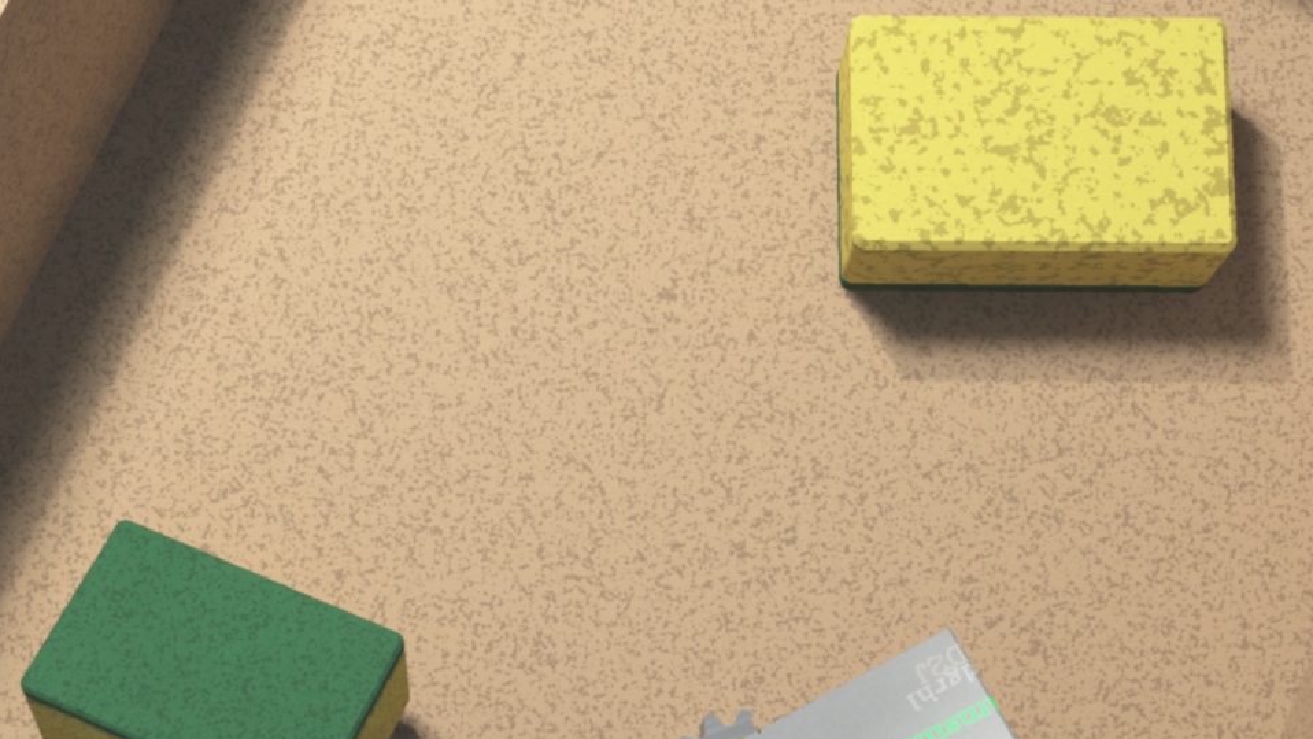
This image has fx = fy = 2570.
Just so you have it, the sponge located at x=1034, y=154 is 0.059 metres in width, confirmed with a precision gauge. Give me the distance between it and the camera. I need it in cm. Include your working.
Physical size = 5.9 cm (given)
Edge pixels: (1036, 17), (1036, 291)
Size in pixels = 291 - 17 = 274 px
Distance from the camera = focal length × physical size / size in pixels = 2570 × 5.9 / 274 = 55.3 cm
